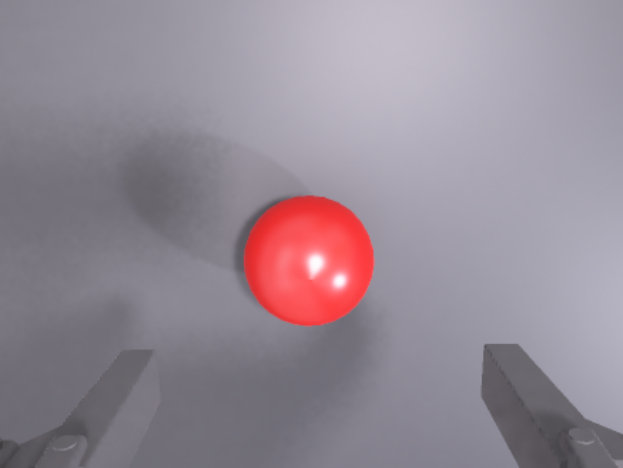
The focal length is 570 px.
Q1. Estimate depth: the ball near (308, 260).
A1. It's about 26.2cm away.

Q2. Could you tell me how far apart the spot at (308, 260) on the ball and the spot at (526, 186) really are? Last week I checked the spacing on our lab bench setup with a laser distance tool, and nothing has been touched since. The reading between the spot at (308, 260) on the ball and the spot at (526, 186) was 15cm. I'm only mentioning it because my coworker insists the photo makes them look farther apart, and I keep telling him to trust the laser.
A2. It's 15cm, as stated.

